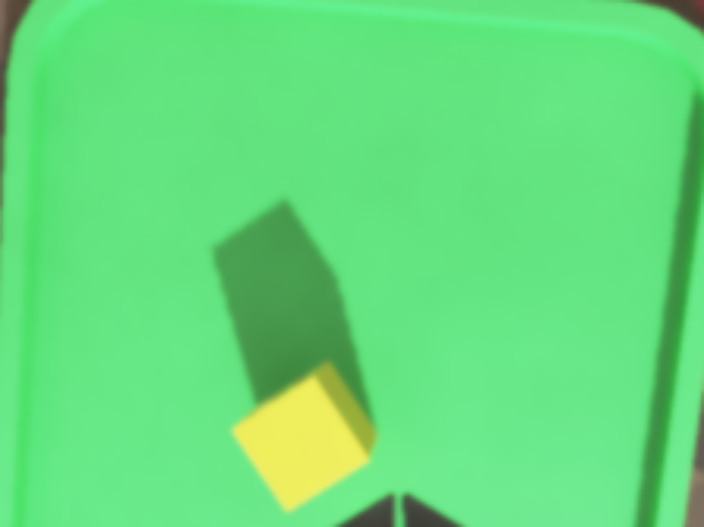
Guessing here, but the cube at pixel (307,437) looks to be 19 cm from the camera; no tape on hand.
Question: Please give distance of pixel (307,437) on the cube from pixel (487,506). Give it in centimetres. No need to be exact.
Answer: around 7 cm

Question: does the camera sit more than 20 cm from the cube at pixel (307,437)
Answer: yes

